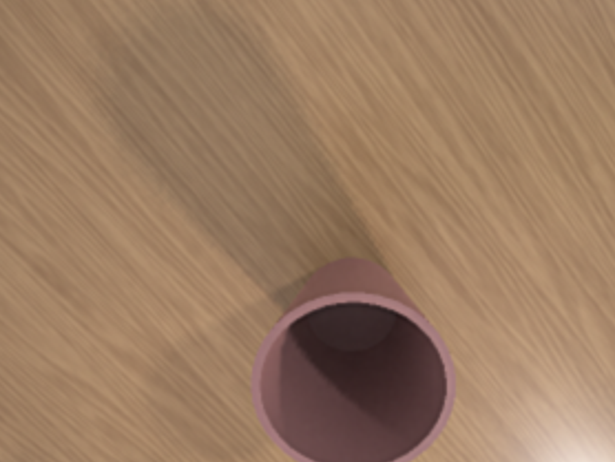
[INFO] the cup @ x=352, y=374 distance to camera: 24.5 cm.
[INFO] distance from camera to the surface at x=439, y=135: 24.6 cm.
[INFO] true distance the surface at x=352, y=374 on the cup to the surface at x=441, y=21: 14.7 cm.
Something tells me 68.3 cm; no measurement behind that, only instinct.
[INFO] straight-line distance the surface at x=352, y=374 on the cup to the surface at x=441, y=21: 14.7 cm.
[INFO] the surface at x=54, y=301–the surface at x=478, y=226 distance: 19.7 cm.
